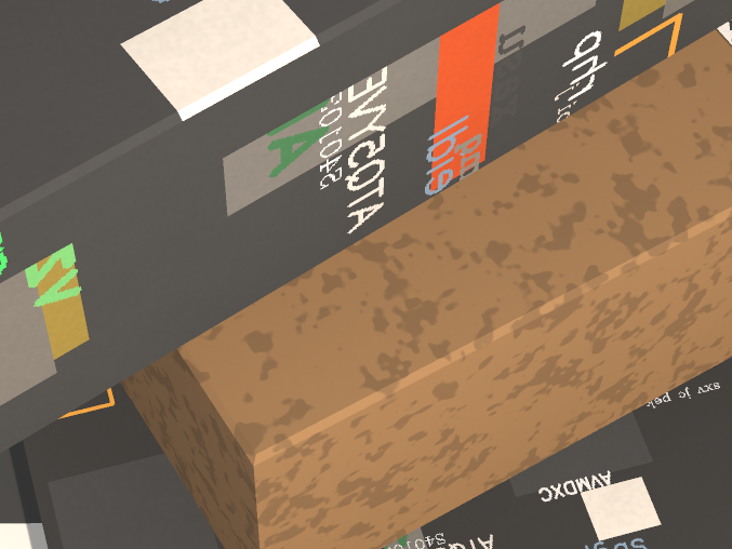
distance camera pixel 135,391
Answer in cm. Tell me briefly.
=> Along the camera's viewing axis, pixel 135,391 is 27.4 centimeters out.
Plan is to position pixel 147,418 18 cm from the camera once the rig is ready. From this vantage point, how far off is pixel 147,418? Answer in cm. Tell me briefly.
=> The distance from the camera to pixel 147,418 is 27.5 centimeters.
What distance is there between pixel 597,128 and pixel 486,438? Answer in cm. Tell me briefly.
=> Taking depth into account, pixel 597,128 and pixel 486,438 are 4.2 centimeters apart.
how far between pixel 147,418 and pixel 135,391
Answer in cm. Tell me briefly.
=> From pixel 147,418 to pixel 135,391 it is 0.4 centimeters.
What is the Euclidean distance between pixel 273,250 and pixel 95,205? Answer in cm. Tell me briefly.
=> The Euclidean distance from pixel 273,250 to pixel 95,205 measures 3.3 centimeters.
